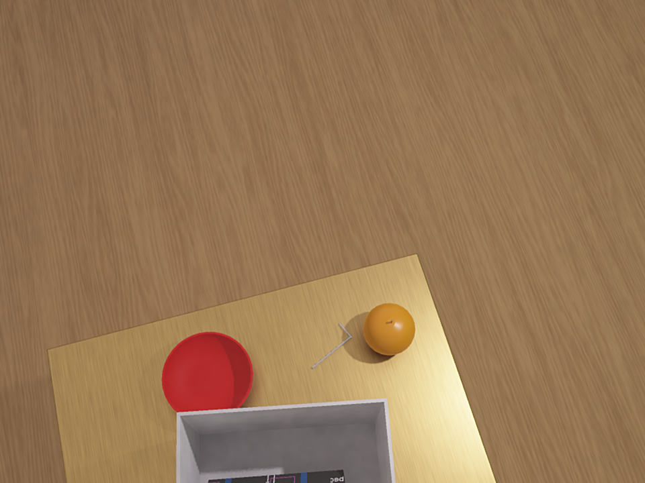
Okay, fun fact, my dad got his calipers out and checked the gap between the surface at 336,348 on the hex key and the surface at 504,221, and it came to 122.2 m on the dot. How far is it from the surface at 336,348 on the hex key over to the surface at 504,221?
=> 122.2 m can't be right. It looks like about 122.2cm.
